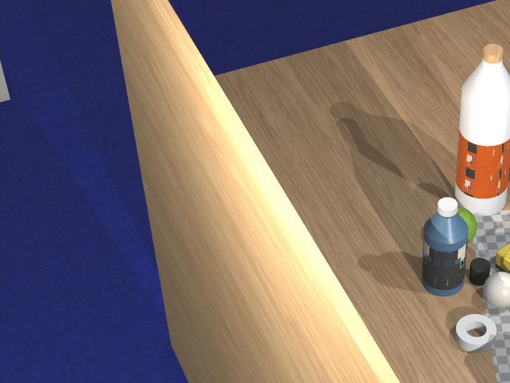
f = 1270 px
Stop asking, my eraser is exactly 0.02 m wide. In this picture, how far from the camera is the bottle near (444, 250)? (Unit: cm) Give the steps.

Real size ~ 6.7 cm
Edge pixels: (423, 245), (466, 247)
Size in the image = sqrt((466 - 423)**2 + (247 - 245)**2) = 43 px
Depth = focal length * real size / size in the image = 1270 * 6.7 / 43 = 197.9 cm
